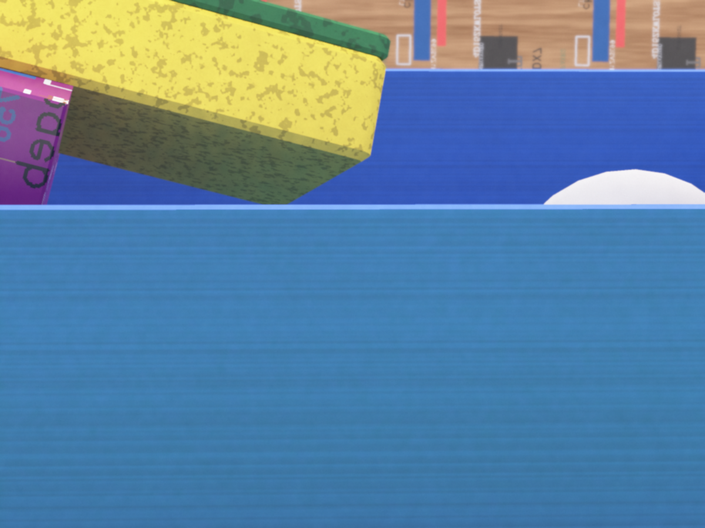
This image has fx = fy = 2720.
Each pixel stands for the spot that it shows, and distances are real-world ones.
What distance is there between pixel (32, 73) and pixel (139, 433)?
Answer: 11.4 cm
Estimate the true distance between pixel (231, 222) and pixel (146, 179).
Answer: 29.6 cm
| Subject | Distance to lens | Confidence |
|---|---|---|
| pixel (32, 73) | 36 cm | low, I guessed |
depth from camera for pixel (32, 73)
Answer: 66 cm
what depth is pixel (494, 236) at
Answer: 58.6 cm
